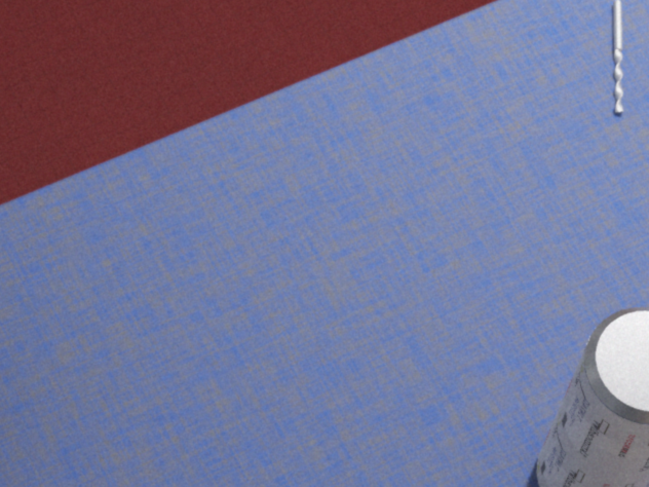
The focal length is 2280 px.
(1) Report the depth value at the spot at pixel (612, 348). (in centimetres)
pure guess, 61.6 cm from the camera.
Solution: About 93.9 cm.
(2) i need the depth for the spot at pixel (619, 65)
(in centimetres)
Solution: About 115.7 cm.
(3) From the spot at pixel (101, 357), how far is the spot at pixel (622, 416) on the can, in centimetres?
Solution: About 26.5 cm.
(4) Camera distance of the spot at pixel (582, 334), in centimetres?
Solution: About 109 cm.
